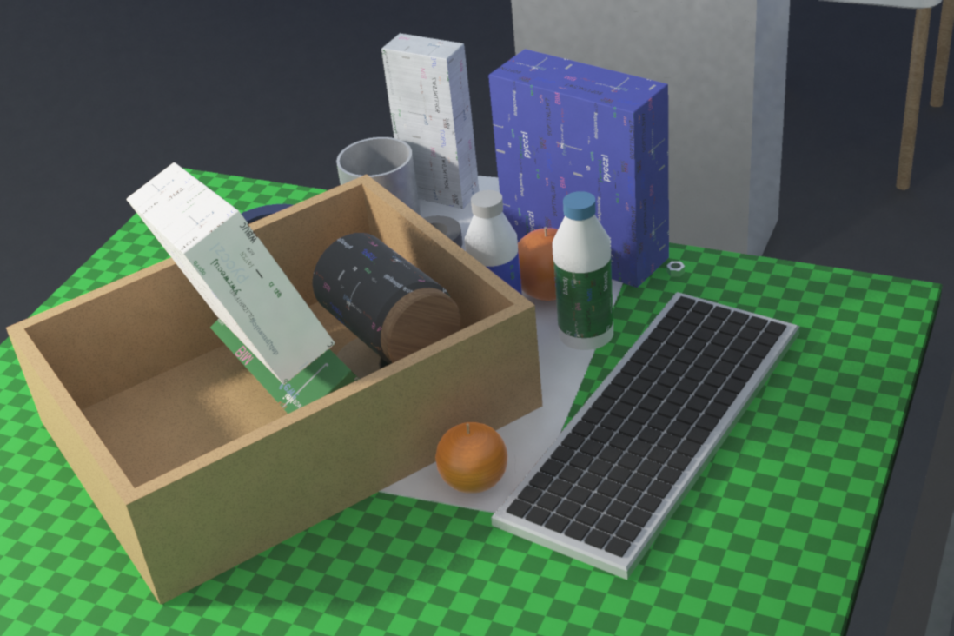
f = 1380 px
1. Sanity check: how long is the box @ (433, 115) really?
0.6 ft.
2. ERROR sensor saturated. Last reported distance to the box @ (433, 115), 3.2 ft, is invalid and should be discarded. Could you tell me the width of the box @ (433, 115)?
0.3 ft.
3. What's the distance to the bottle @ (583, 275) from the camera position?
4.3 ft.
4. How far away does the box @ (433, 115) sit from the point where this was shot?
5 ft.
